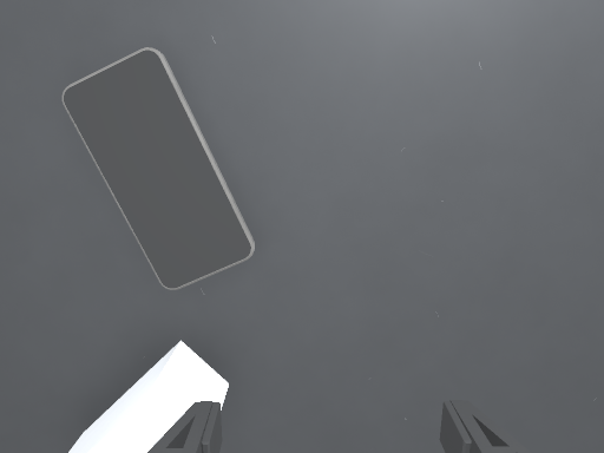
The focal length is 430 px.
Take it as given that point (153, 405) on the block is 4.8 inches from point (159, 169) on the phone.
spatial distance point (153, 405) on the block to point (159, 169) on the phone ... 4.8 inches.
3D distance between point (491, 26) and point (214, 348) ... 9.5 inches.
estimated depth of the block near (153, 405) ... 8.2 inches.
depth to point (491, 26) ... 8.8 inches.
